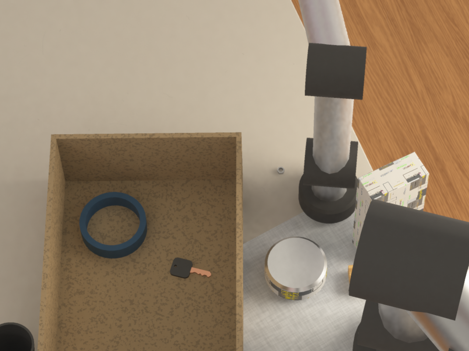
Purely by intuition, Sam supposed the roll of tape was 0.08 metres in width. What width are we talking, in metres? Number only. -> 0.09
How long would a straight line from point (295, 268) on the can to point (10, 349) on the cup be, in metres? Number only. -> 0.4
